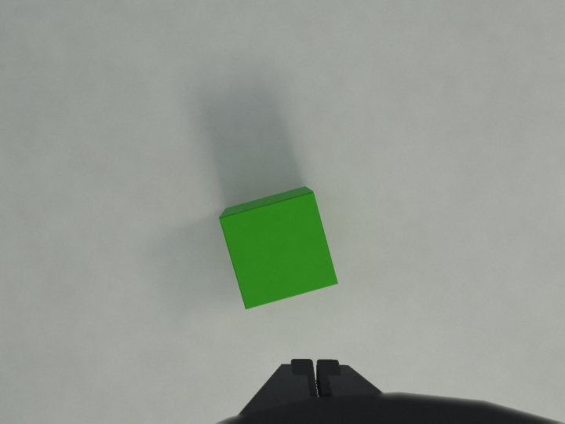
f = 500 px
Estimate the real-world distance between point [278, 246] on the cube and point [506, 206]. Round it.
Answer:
Around 14cm.
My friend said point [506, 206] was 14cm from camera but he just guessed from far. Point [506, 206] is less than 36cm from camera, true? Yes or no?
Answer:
Yes.
